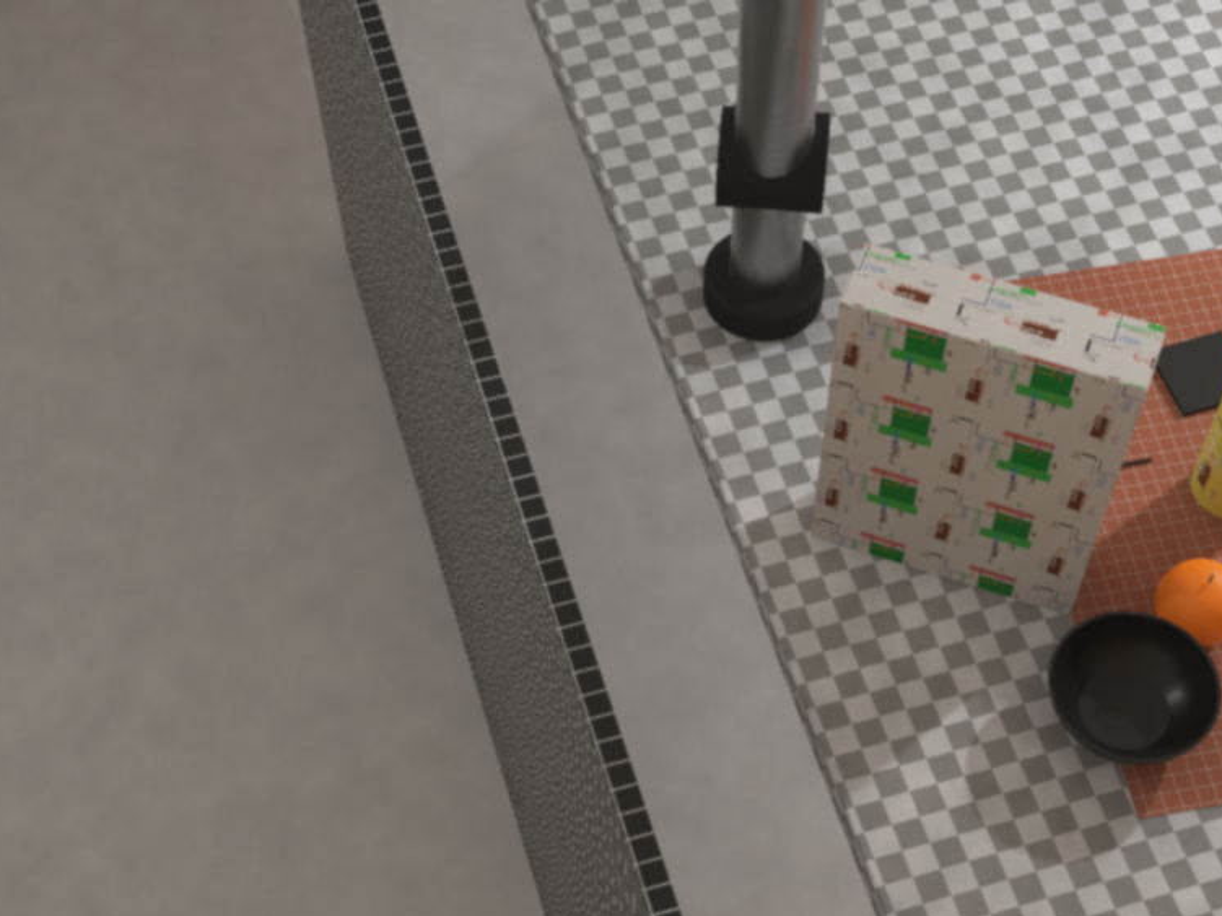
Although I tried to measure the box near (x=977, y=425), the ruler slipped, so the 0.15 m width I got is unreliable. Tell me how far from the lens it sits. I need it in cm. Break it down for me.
Physical span: about 20.4 cm
Endpoints: (830, 383), (1118, 471)
Apparent span = sqrt((1118 - 830)^2 + (471 - 383)^2) = 301 px
Focal length: about 2060 px
Distance from the camera = focal length * physical span / apparent span = 2060 * 20.4 / 301 = 139.6 cm
